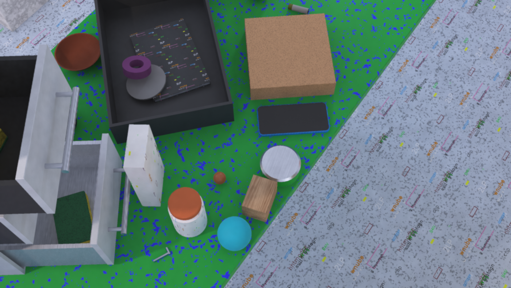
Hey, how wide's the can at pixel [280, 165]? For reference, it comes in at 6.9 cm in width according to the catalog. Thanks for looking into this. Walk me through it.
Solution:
True span ≈ 6.9 cm (from the question)
No estimate is needed, so the answer is 6.9 cm.
